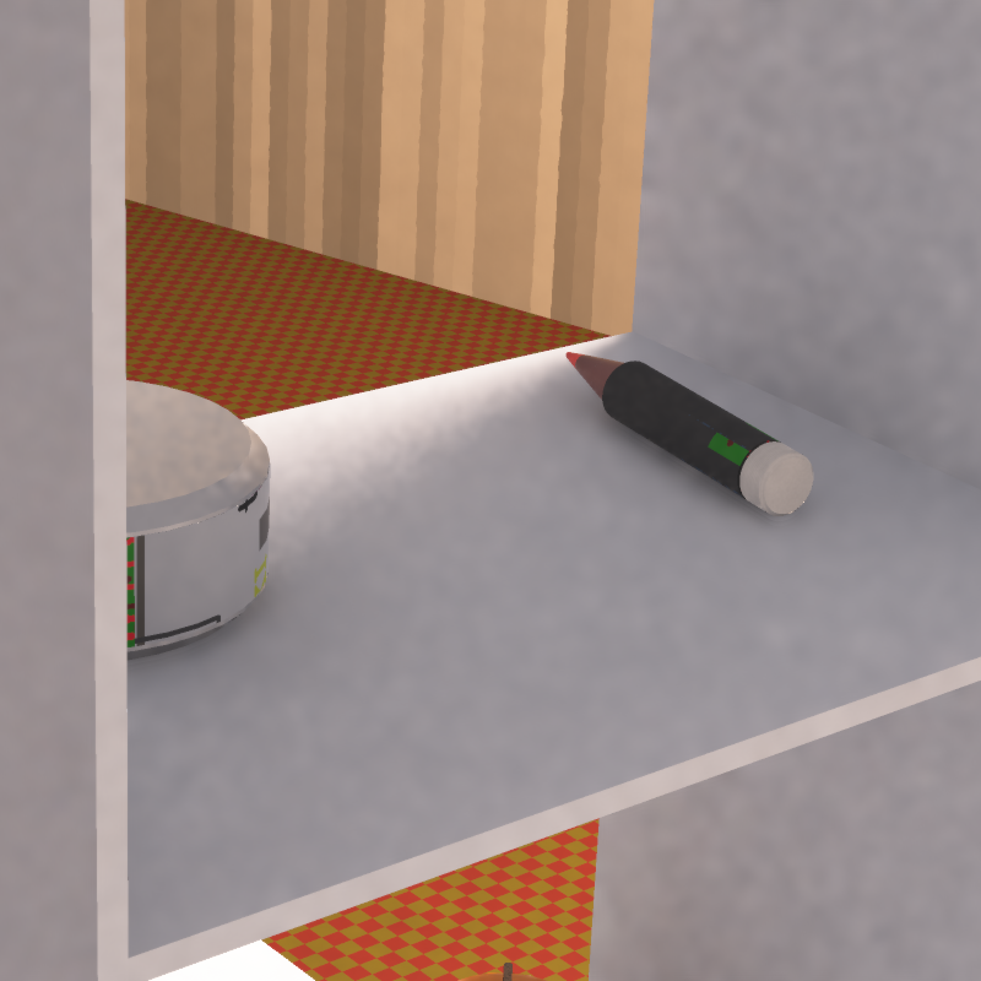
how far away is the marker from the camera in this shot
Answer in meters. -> approx. 0.721 m
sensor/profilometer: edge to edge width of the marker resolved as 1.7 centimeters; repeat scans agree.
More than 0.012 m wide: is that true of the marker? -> yes
